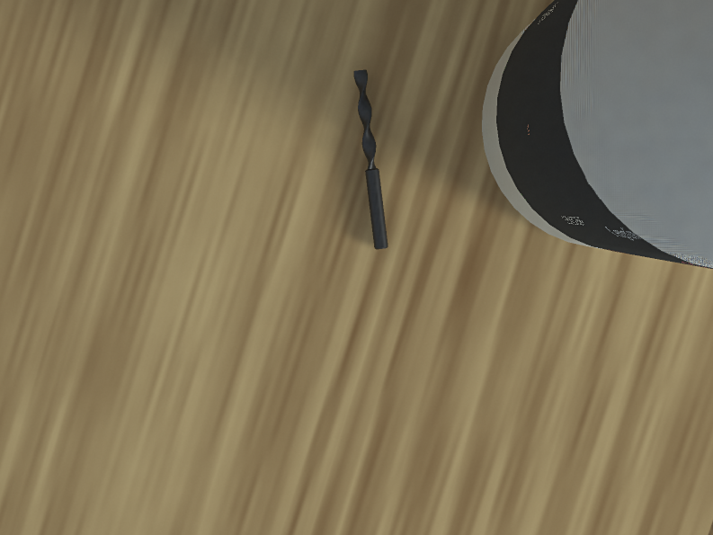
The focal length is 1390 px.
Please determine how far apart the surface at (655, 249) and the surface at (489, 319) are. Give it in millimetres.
150 millimetres
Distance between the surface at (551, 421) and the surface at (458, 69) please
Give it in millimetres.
112 millimetres
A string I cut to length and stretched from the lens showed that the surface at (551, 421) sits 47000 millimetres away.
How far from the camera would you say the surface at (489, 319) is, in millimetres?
427 millimetres
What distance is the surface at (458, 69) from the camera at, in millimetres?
423 millimetres
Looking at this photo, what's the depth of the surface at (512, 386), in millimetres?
428 millimetres
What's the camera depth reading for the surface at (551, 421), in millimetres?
It looks closer to 429 millimetres, so I'd double-check that 47000 millimetres.
